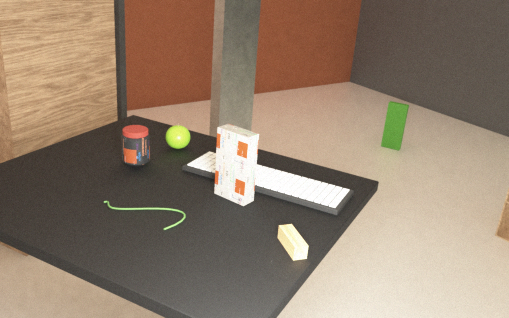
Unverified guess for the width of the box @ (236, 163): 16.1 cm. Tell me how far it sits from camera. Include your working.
Actual span ~ 10.0 cm
Edges: (216, 163), (256, 166)
Span in the image = sqrt((256 - 216)**2 + (166 - 163)**2) = 40 px
Focal length ~ 520 px
Depth = focal length * actual span / span in the image = 520 * 10.0 / 40 = 130.0 cm
